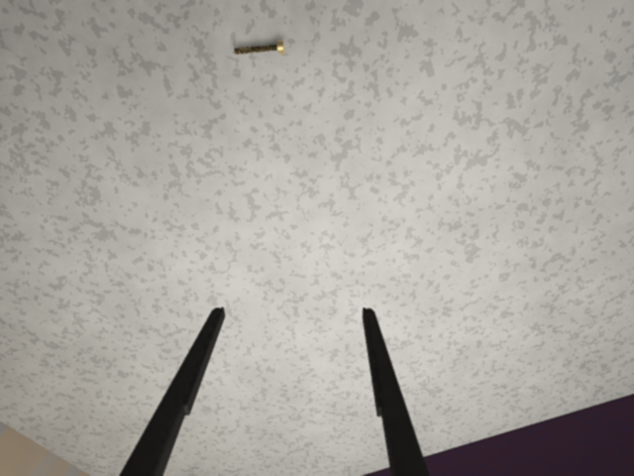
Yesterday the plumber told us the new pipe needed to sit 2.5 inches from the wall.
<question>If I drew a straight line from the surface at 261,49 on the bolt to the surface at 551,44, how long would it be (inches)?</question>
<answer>around 9.2 inches</answer>
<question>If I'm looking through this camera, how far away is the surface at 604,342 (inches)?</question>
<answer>around 17.5 inches</answer>
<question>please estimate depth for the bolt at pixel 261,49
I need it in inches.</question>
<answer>around 10.4 inches</answer>
